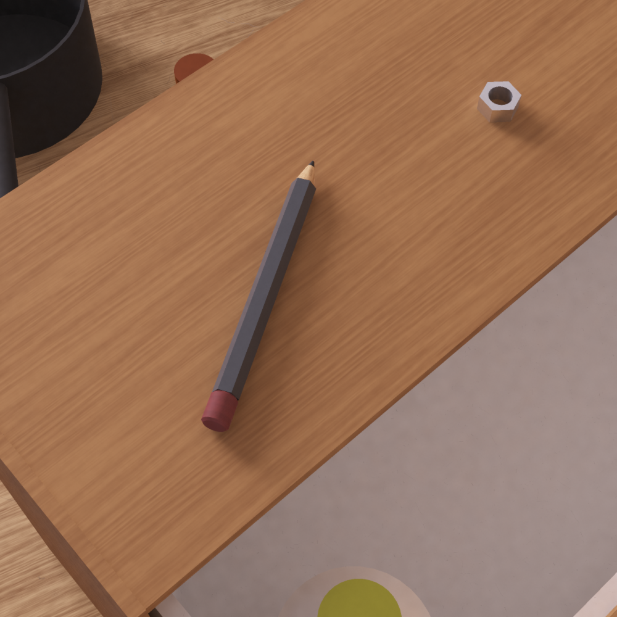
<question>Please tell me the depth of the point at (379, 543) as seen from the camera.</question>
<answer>~54 cm.</answer>
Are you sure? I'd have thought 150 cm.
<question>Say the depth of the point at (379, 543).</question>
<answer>~54 cm.</answer>
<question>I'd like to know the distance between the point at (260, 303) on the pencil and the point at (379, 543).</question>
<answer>~18.6 cm.</answer>
